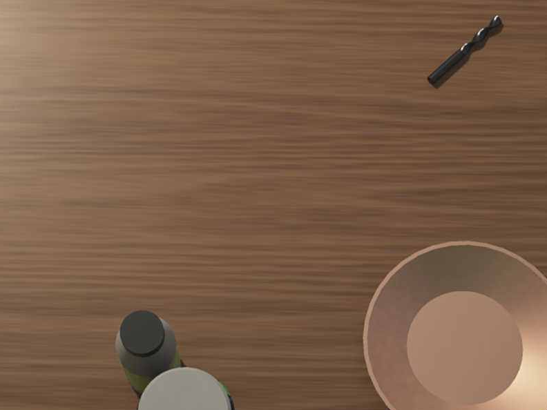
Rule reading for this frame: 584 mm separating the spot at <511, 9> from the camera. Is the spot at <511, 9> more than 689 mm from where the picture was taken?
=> No
